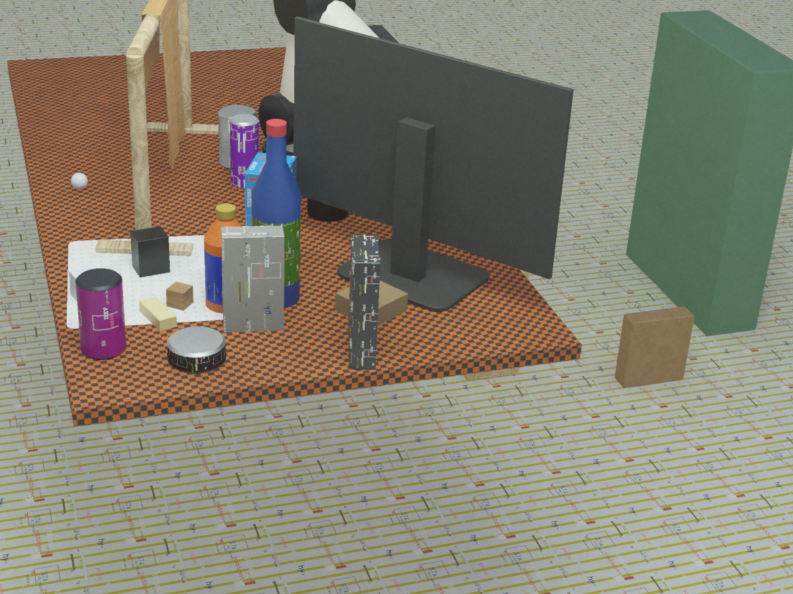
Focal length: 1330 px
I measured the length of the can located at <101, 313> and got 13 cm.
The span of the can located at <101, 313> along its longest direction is 13 cm.
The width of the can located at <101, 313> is 6 cm.
